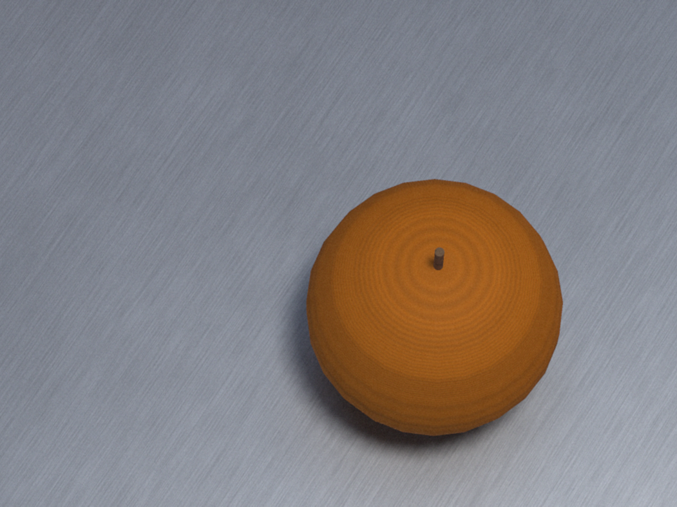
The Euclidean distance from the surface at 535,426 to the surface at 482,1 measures 132 millimetres.
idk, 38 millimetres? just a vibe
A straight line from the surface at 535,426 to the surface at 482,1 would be 132 millimetres long.
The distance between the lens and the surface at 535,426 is 774 millimetres.
